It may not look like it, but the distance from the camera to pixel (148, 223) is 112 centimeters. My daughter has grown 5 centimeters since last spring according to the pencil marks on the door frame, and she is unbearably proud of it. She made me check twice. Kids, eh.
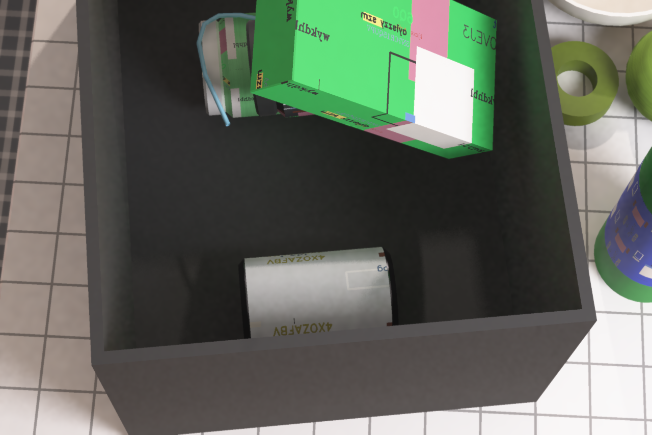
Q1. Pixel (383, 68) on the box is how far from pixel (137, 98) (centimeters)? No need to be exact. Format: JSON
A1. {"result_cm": 32}

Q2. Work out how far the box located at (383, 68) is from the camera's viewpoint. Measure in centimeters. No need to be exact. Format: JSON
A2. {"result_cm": 90}

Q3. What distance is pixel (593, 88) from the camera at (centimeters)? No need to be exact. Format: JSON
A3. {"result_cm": 117}

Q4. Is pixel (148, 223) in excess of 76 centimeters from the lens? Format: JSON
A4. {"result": true}

